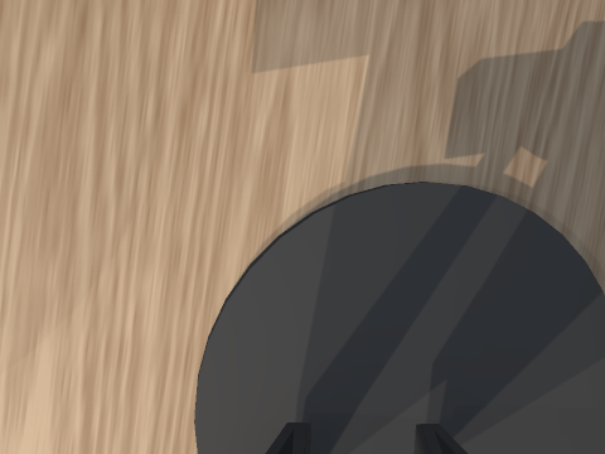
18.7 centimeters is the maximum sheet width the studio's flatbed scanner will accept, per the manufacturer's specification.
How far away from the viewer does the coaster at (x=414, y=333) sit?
12.7 centimeters
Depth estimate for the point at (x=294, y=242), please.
12 centimeters
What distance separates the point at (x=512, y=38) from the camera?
12.8 centimeters
